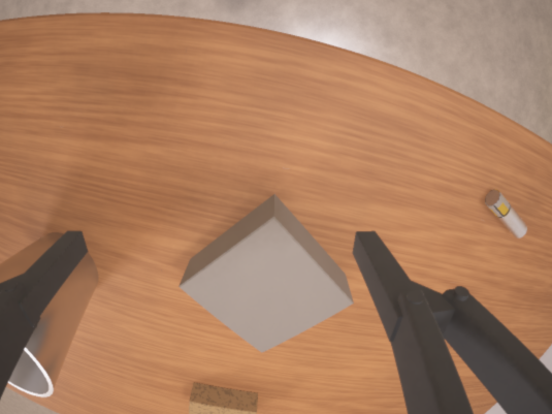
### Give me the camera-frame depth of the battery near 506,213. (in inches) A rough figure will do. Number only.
7

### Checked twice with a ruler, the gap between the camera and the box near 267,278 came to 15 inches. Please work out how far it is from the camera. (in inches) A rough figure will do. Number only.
15

